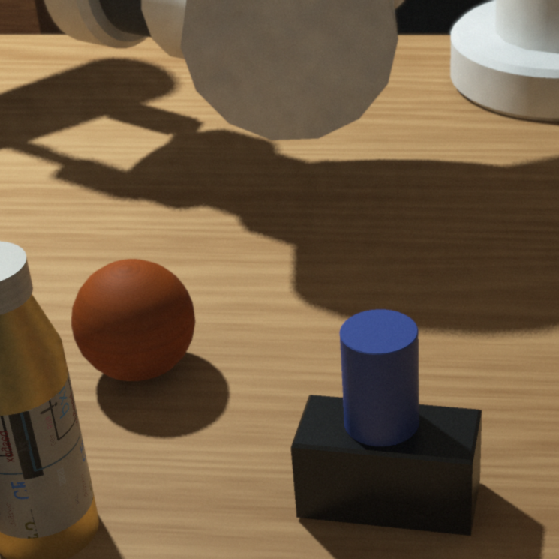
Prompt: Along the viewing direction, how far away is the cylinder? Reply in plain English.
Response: I'd say 47.2 cm.

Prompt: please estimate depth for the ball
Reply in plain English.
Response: The ball sits about 56.2 cm away.

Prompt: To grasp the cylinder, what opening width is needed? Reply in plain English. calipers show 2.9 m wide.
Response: About 2.9 cm, going by the photo. Is 2.9 m a typo?

